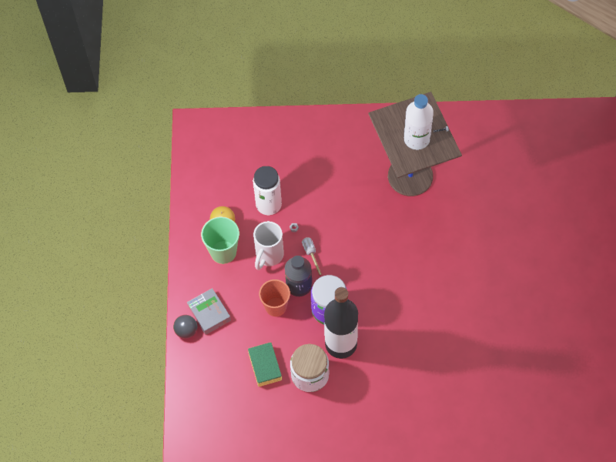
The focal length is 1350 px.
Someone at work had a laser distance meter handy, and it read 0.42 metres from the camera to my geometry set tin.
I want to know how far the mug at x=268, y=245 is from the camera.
roughly 3.3 metres

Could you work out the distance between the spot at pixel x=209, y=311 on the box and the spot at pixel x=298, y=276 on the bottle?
roughly 0.23 metres

